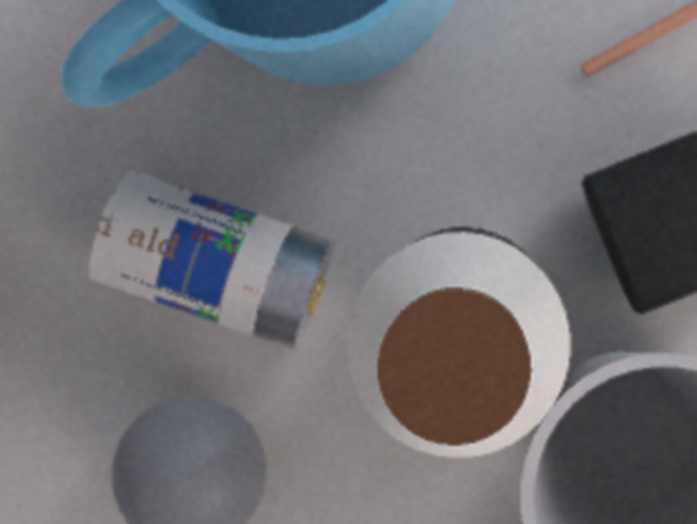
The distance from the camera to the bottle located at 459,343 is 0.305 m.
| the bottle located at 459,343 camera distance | 0.305 m. |
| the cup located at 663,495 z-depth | 0.451 m. |
